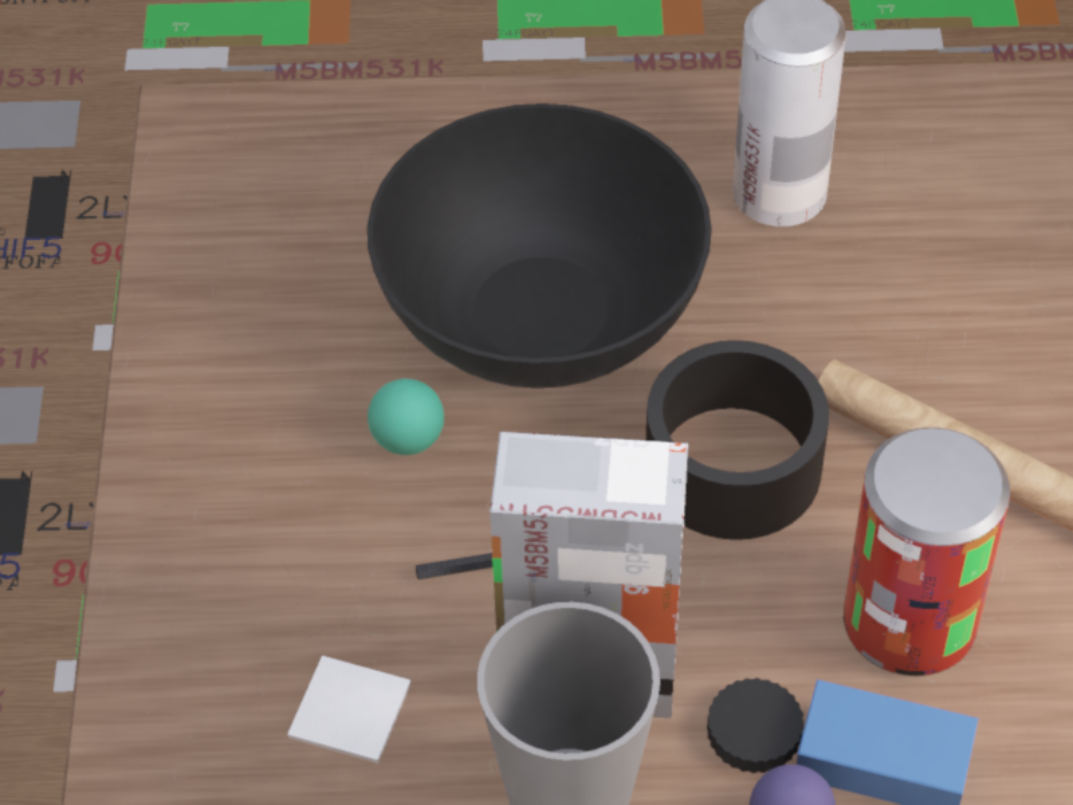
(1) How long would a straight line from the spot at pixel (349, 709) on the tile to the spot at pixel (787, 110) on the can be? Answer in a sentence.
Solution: My estimate is 39.1 cm.
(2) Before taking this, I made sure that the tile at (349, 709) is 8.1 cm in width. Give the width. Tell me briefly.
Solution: 8.1 cm
